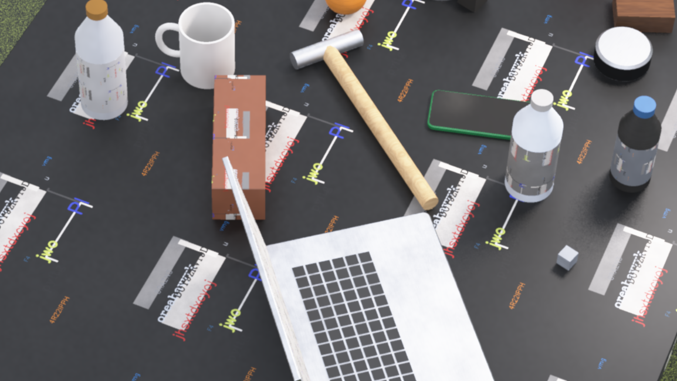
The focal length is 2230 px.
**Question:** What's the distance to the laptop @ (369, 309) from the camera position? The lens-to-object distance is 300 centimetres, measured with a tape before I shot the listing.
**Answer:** 300 centimetres.

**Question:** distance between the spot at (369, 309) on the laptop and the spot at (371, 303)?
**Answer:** 1 centimetre.

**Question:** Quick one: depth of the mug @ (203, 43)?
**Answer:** 317 centimetres.

